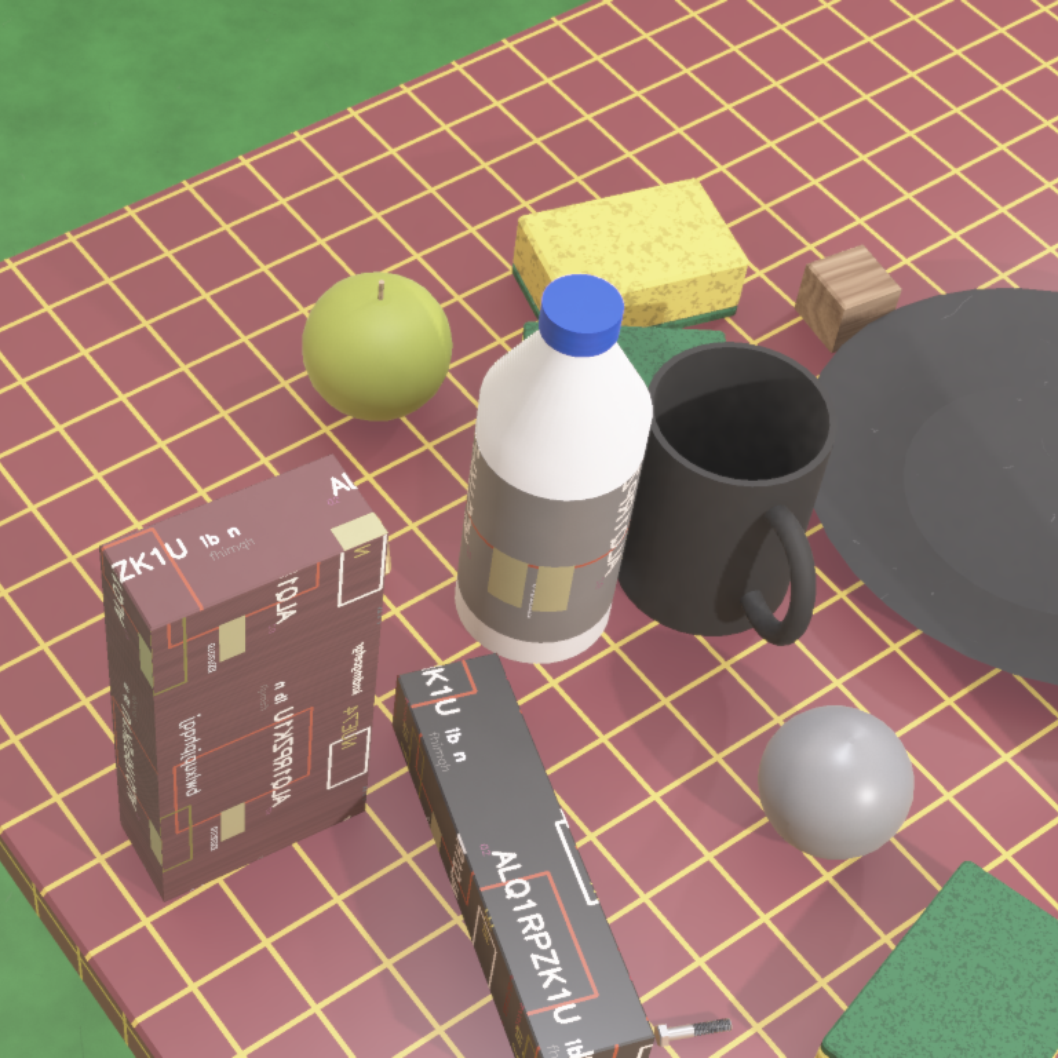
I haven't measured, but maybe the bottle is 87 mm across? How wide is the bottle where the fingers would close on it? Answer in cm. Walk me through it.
Depth ≈ 88.7 cm
Opposite edges: (471, 456), (639, 479)
Size in pixels = √((639 − 471)² + (479 − 456)²) = 170 px
Focal length ≈ 2290 px
Real size = depth × size in pixels / focal length = 88.7 × 170 / 2290 = 6.6 cm
